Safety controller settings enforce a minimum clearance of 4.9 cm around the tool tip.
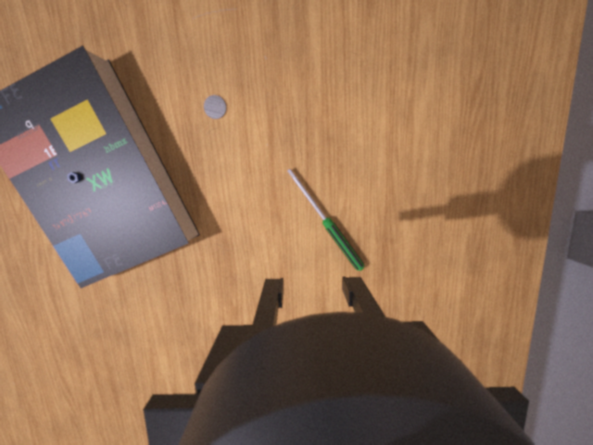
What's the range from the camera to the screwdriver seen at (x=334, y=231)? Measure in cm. 29.5
